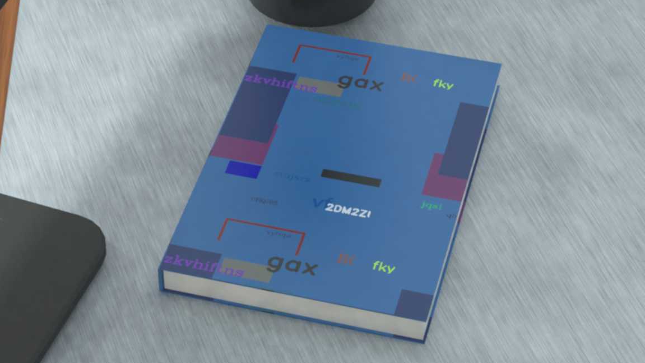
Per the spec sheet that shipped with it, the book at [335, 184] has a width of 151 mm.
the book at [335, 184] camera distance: 1056 mm
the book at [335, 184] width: 151 mm
